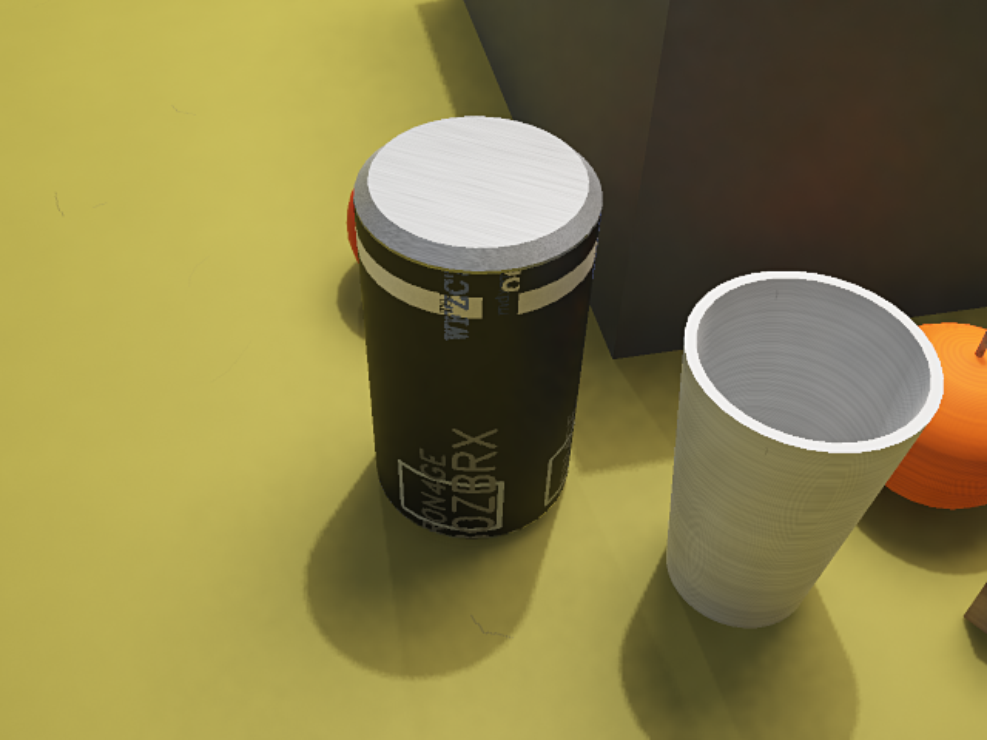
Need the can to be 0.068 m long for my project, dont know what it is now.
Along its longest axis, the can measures 0.132 m.
